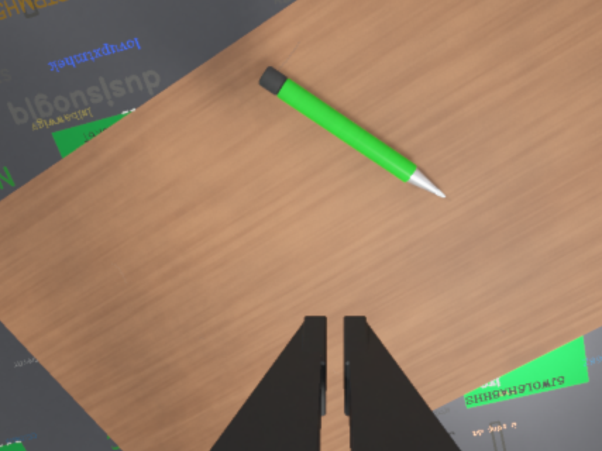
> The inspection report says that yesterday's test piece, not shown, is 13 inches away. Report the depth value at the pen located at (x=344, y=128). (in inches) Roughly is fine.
Roughly 9 inches.
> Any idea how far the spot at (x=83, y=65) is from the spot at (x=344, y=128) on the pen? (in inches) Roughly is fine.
5 inches or so.
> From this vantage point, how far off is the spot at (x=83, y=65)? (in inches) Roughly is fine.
9 inches from the camera.
